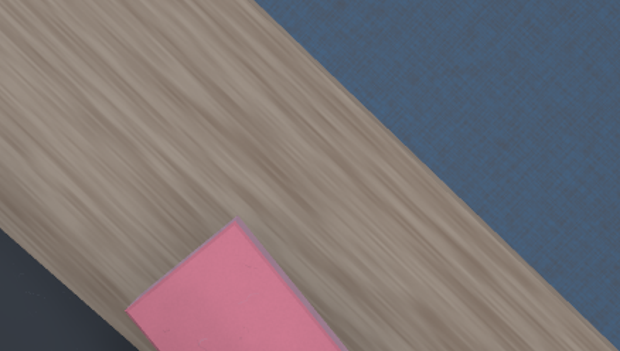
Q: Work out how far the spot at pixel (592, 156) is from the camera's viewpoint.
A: Roughly 1.03 m
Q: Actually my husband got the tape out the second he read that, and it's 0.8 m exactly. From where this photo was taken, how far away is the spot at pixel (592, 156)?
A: 0.8 m
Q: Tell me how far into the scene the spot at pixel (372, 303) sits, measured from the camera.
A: Roughly 0.186 m
